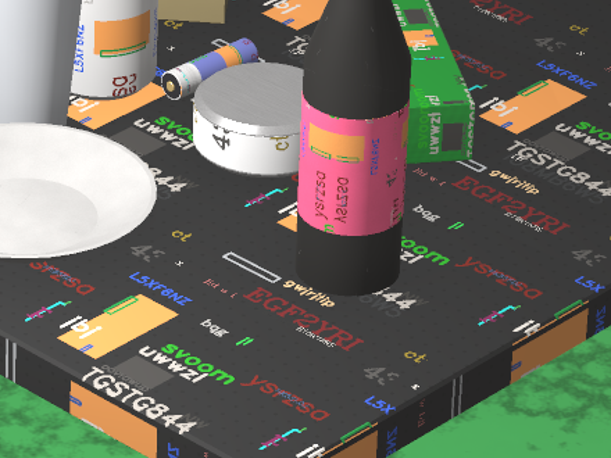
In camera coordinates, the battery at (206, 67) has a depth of 9 ft.
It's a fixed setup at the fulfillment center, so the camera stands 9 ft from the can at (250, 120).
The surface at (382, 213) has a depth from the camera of 9 ft.
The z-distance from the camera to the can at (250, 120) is 9 ft.
